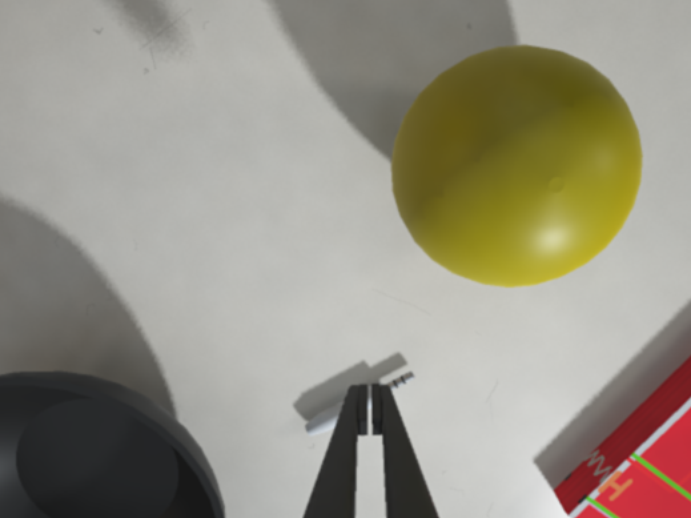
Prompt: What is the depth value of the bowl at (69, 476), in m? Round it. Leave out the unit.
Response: 0.2

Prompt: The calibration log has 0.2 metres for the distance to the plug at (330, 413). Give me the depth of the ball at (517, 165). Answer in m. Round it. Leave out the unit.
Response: 0.11

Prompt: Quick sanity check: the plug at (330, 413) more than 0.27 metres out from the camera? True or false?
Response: false

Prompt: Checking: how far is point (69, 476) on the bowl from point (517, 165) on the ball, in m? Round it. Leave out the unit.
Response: 0.23

